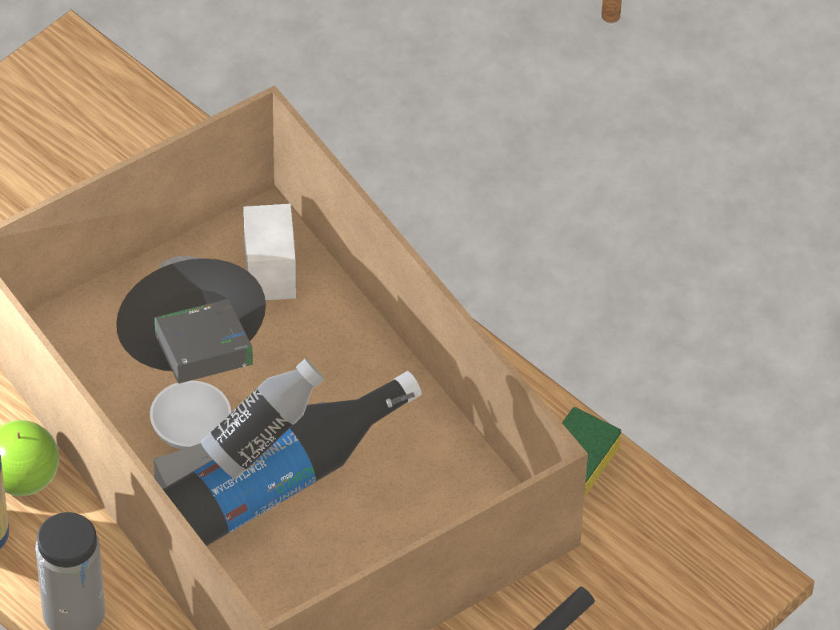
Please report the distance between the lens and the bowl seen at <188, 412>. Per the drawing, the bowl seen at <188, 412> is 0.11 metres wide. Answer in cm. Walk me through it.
Physical span = 11.0 cm (your figure)
Edges: (160, 437), (212, 385)
Span in pixels = √((212 − 160)² + (437 − 385)²) = 74 px
Focal length ≈ 4050 px
Depth = focal length × physical span / span in pixels = 4050 × 11.0 / 74 = 602.0 cm
